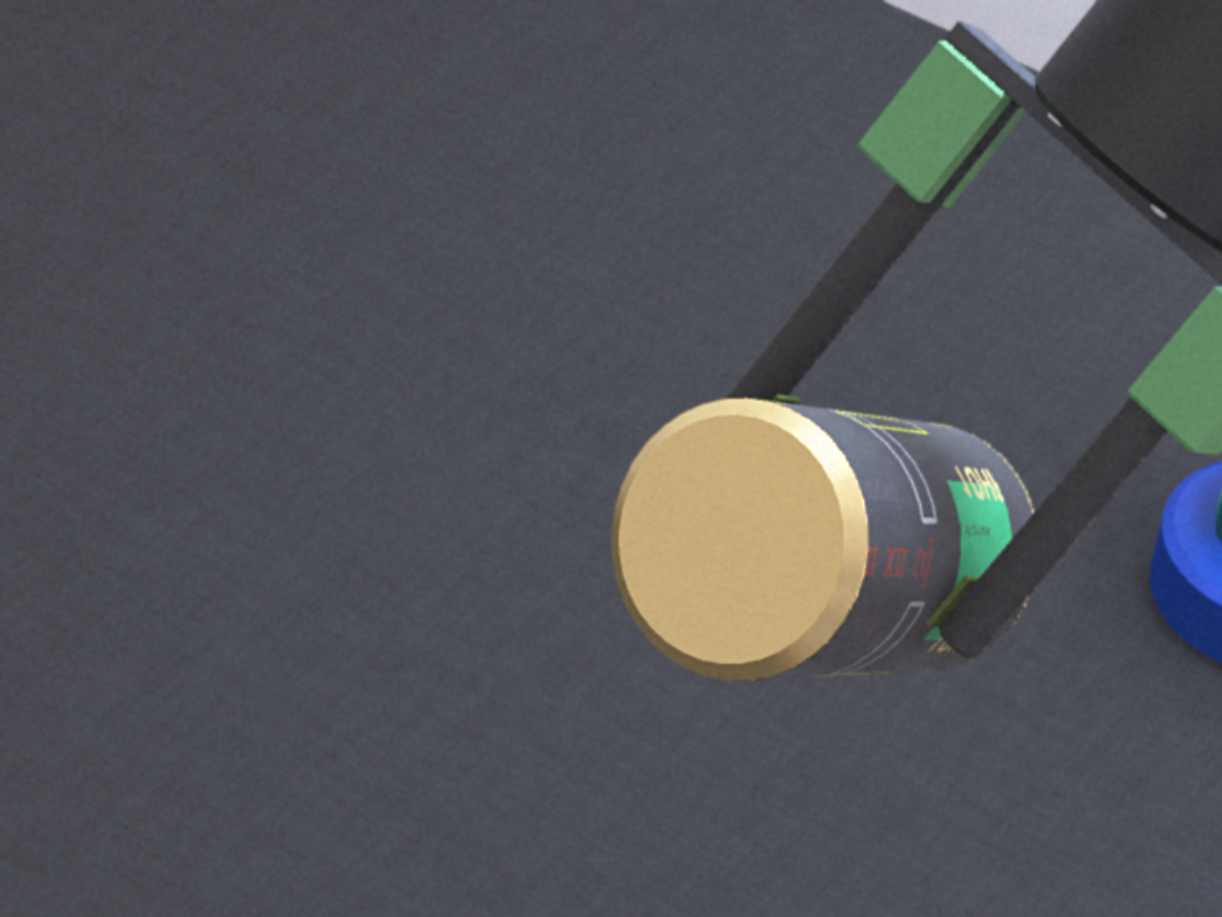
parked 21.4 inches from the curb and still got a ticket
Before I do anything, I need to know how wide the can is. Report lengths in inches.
My estimate is 2.5 inches.
